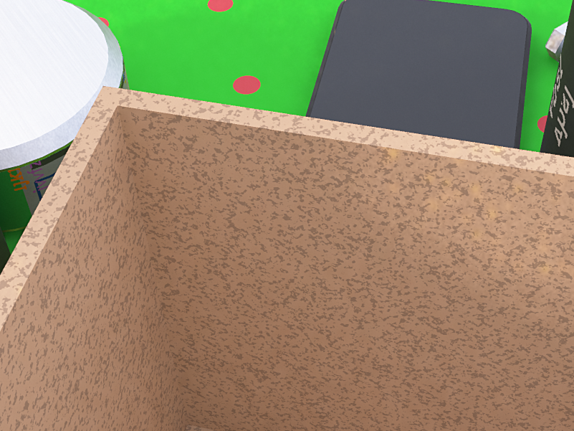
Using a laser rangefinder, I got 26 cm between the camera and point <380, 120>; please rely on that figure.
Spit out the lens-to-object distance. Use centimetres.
26
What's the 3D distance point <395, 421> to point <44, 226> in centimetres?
8.6
